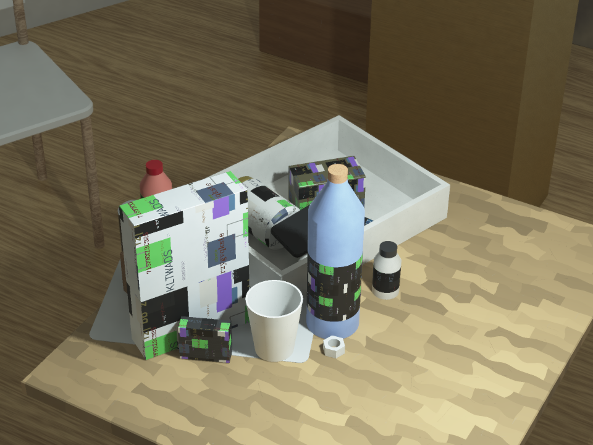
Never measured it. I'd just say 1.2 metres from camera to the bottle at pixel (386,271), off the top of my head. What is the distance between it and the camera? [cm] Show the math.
Physical size ≈ 4.6 cm
Opposite edges: (373, 269), (400, 271)
Size in pixels = sqrt((400 - 373)^2 + (271 - 269)^2) = 27 px
Focal length ≈ 1280 px
Distance from the camera = focal length * physical size / size in pixels = 1280 * 4.6 / 27 = 218.1 cm
